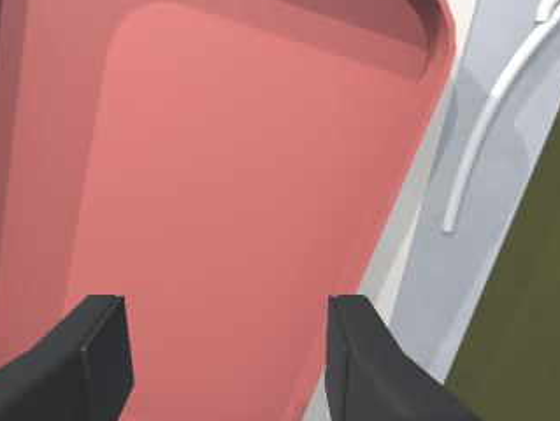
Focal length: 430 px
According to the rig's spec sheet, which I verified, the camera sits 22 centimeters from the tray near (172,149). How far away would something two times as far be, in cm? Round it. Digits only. 44
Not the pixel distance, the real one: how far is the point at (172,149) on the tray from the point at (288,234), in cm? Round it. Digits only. 8
